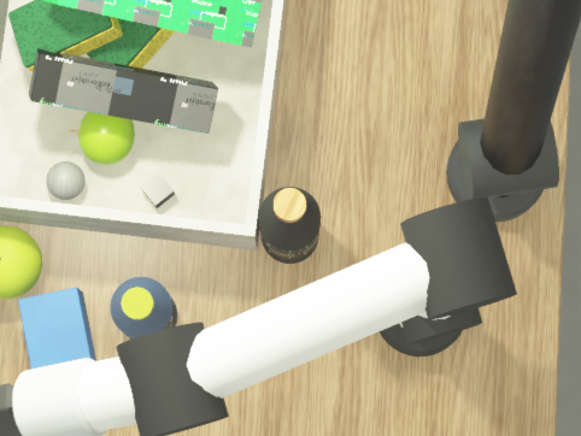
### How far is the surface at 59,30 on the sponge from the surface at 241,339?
They're about 1.8 ft apart.

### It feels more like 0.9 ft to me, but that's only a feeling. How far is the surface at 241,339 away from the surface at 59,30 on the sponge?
That's roughly 1.8 ft.

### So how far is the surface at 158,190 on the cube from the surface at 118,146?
Just about 0.2 ft.

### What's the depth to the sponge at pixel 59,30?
The depth is 6.3 ft.

